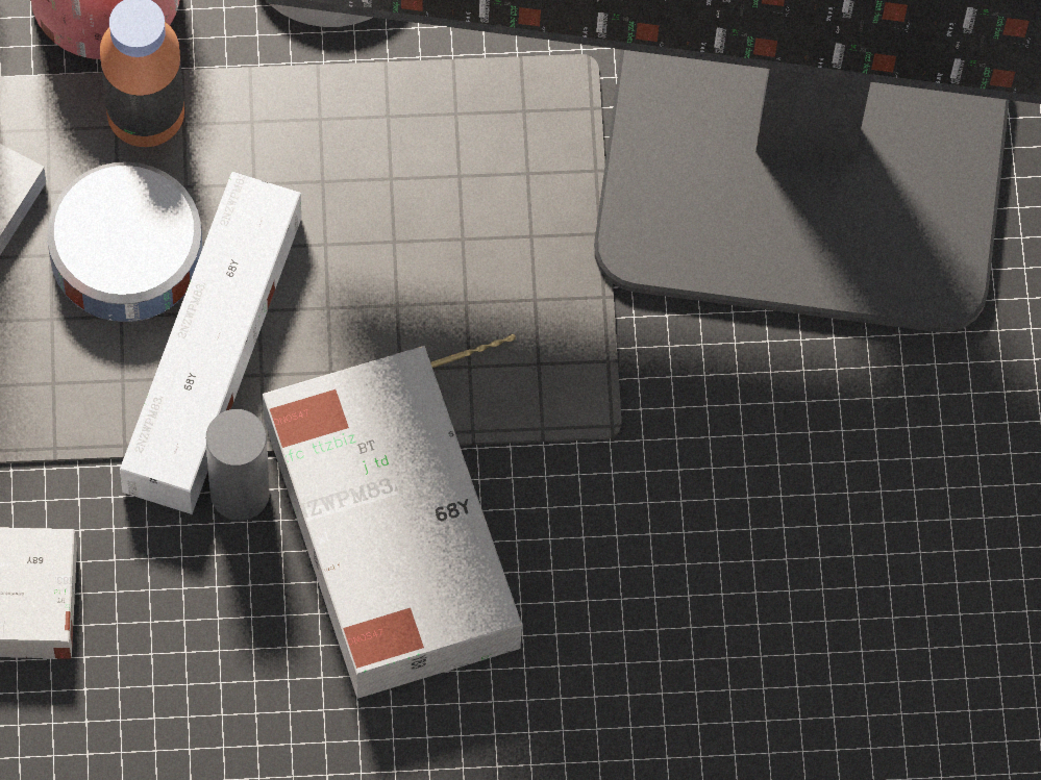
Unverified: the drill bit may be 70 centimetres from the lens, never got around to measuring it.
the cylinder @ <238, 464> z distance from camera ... 281 centimetres.
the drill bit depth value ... 292 centimetres.
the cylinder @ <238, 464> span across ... 3 centimetres.
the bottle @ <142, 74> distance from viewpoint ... 289 centimetres.
